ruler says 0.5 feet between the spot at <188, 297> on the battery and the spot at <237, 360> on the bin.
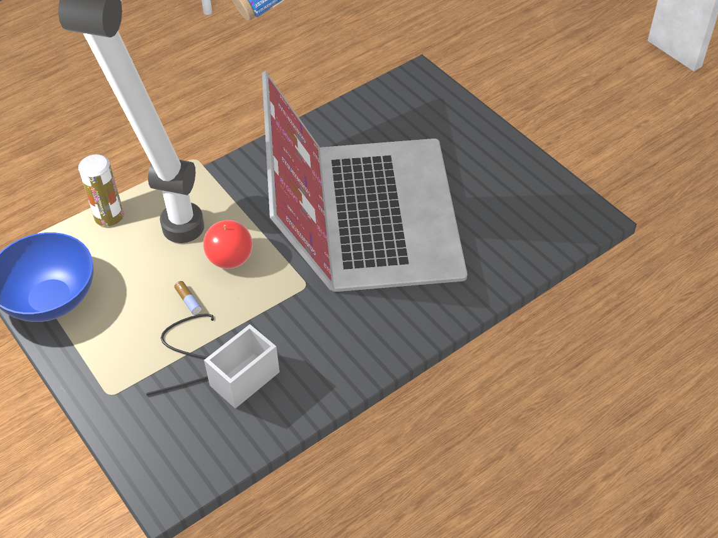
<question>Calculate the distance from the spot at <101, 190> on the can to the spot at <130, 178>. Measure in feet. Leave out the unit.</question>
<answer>3.5</answer>
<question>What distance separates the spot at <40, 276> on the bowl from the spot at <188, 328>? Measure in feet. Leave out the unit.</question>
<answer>0.9</answer>
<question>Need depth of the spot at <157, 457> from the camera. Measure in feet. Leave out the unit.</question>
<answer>4.9</answer>
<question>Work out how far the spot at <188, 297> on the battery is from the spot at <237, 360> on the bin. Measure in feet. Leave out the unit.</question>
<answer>0.5</answer>
